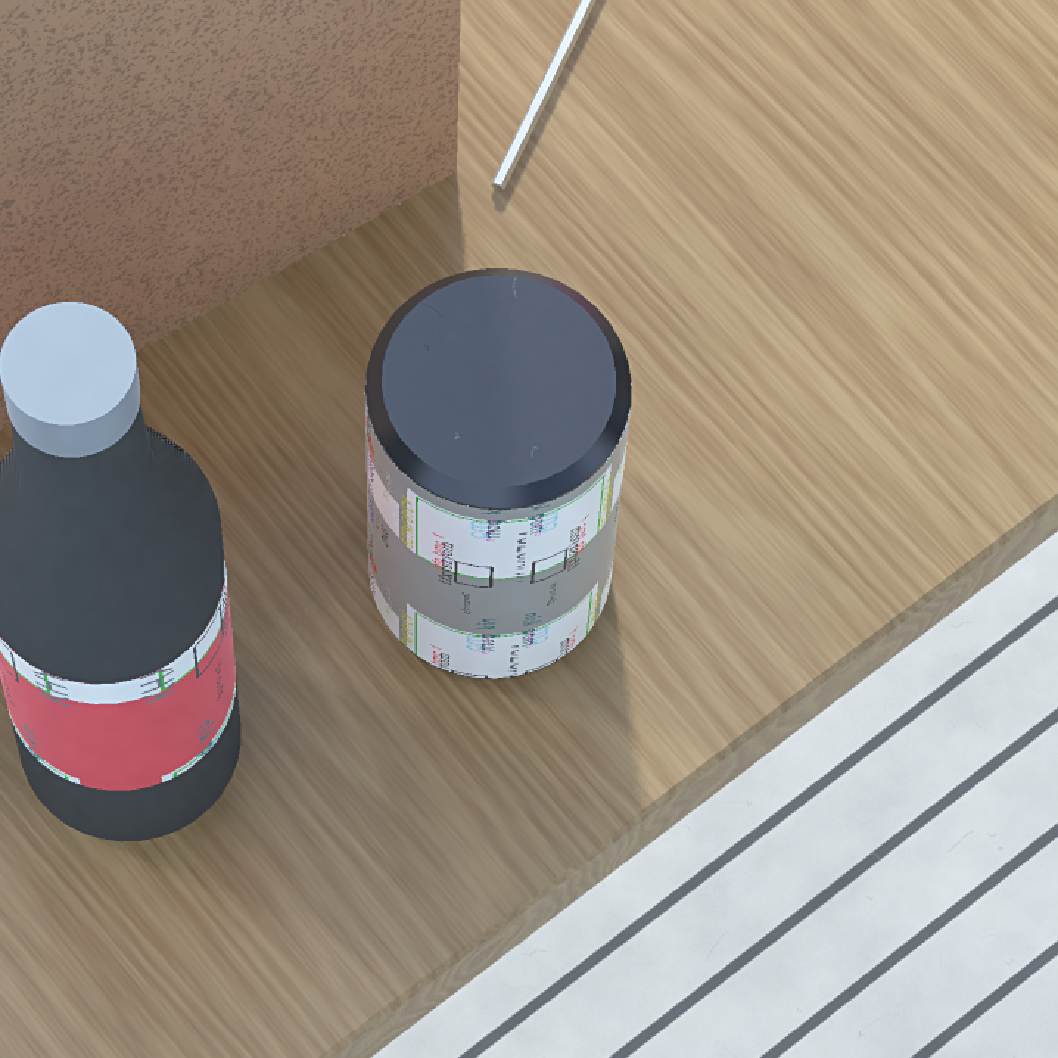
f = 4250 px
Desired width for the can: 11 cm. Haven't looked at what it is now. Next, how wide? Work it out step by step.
Depth ≈ 106.7 cm
Edge pixels: (367, 473), (622, 473)
Span in pixels = 622 − 367 = 255 px
Physical span = depth × span in pixels / focal length = 106.7 × 255 / 4250 = 6.4 cm
